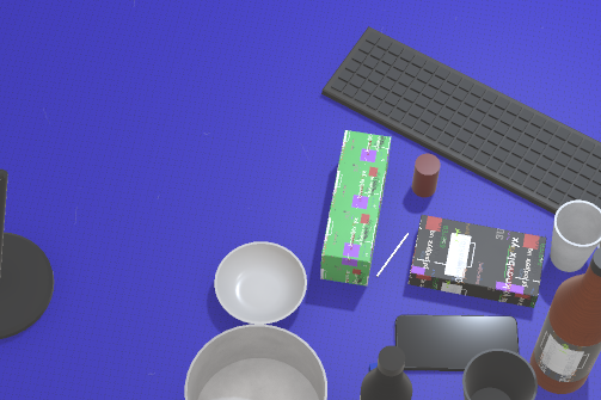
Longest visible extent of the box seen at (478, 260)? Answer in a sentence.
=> Along its longest axis, the box seen at (478, 260) measures 0.5 ft.
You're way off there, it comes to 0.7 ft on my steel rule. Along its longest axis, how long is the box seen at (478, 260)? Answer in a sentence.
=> The longest visible dimension of the box seen at (478, 260) is 0.7 ft.
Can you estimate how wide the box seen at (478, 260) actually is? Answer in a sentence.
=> The span of the box seen at (478, 260) from edge to edge is 0.4 ft.
